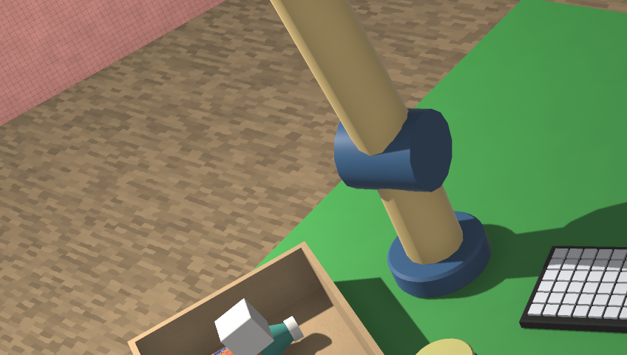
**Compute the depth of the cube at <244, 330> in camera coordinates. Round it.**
1.9 m

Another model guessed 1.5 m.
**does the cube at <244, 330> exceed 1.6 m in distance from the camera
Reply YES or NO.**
YES

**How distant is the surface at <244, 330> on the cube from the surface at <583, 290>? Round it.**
0.4 m

